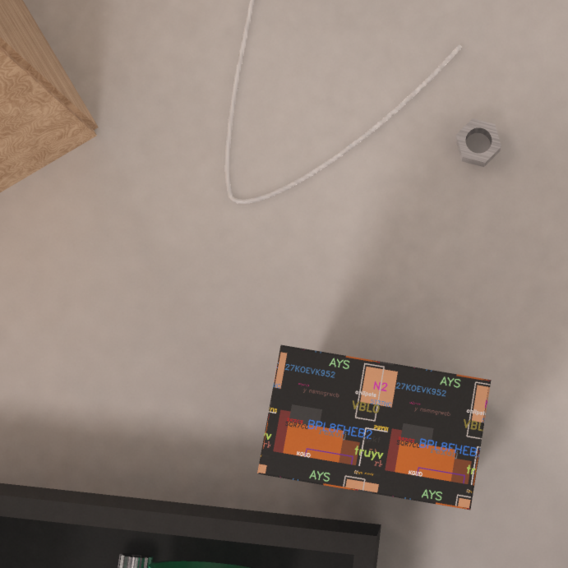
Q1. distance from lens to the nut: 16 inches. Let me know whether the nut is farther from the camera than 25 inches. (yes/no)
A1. No

